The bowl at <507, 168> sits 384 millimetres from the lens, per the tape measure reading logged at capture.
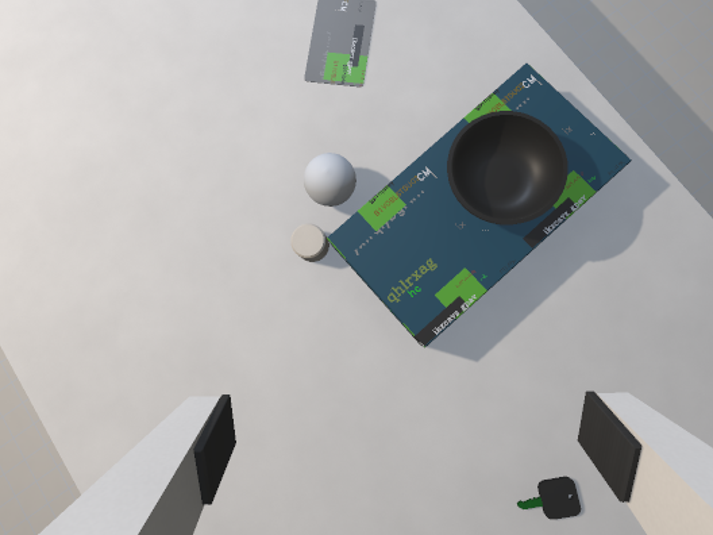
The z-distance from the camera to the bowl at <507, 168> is 384 millimetres.
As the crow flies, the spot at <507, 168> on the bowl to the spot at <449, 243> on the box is 88 millimetres.
